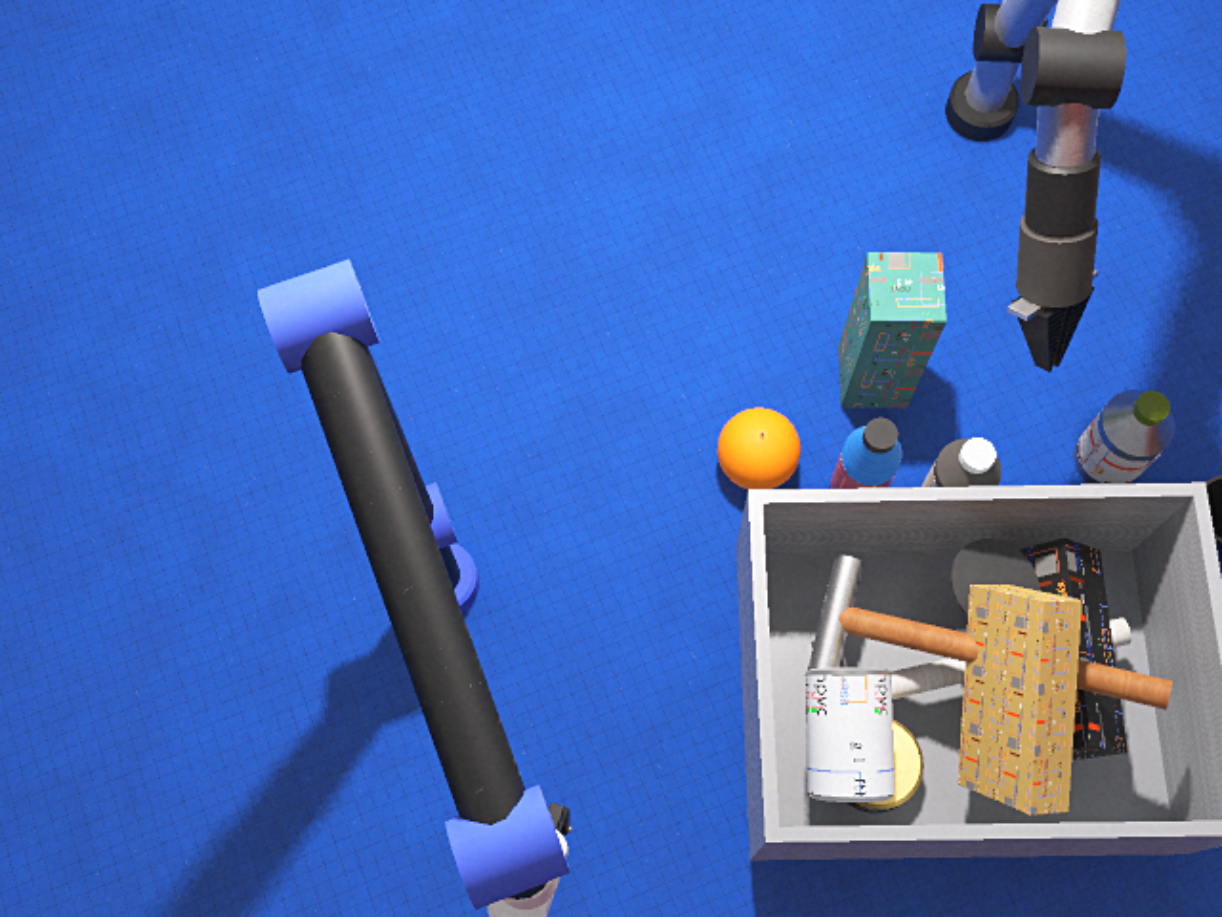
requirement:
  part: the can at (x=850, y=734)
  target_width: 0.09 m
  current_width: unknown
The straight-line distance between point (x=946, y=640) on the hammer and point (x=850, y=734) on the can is 0.13 m.
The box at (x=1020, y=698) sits 1.19 m from the camera.
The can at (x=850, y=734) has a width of 0.07 m.
